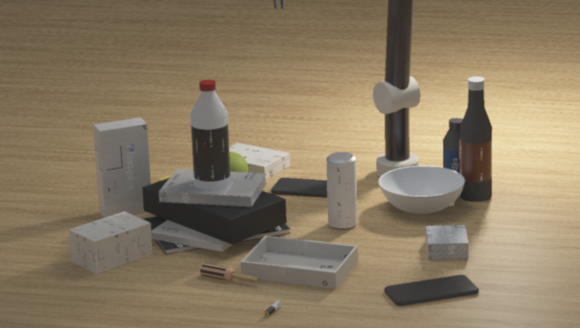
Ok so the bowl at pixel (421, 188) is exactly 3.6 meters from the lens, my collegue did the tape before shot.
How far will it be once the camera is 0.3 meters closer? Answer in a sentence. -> That comes to 3.3 meters.
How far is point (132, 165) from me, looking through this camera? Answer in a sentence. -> Along the camera's viewing axis, point (132, 165) is 3.53 meters out.
